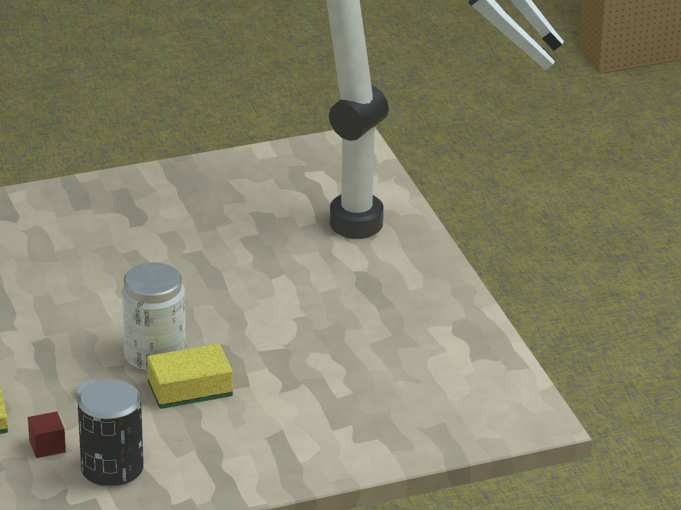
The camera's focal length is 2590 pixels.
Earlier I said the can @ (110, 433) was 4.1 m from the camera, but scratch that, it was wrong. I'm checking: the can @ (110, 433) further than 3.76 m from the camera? no
